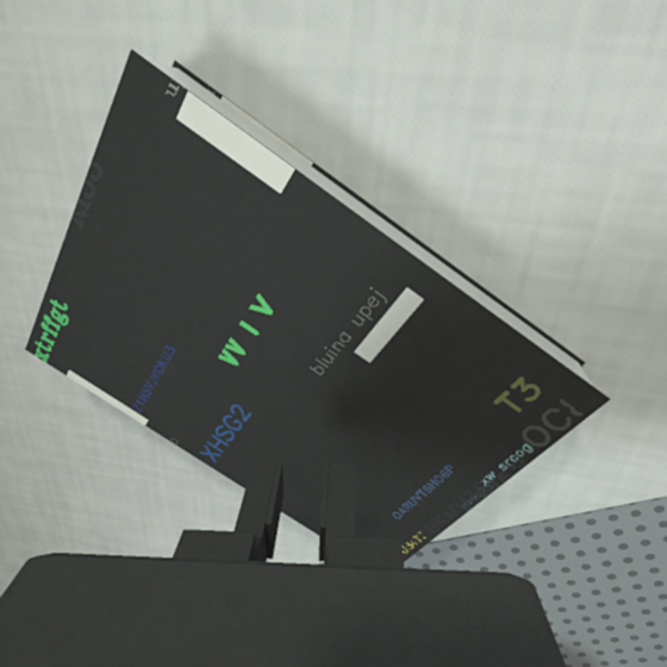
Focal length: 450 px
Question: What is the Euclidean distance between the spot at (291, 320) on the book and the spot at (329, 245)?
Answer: about 2.9 cm

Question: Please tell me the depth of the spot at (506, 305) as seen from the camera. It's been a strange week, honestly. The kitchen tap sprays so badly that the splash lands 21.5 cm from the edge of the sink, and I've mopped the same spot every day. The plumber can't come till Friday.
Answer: about 16 cm

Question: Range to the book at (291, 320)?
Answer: about 15.1 cm

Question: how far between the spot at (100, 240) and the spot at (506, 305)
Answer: about 14.2 cm

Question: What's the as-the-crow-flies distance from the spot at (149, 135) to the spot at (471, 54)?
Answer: about 9.8 cm

